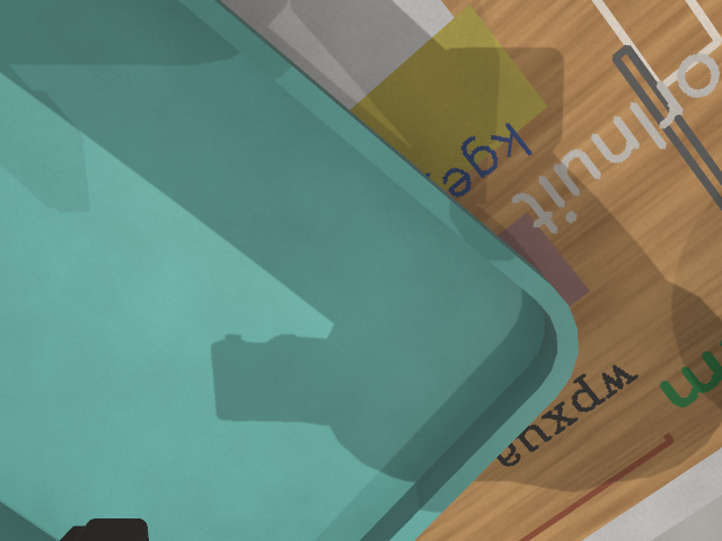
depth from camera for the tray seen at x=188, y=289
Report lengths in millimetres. 186 mm
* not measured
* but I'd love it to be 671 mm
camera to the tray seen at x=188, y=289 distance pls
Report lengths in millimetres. 186 mm
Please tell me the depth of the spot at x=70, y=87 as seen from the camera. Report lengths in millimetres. 174 mm
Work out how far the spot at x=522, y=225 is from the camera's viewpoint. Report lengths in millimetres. 178 mm
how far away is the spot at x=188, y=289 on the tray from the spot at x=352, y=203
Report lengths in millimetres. 54 mm
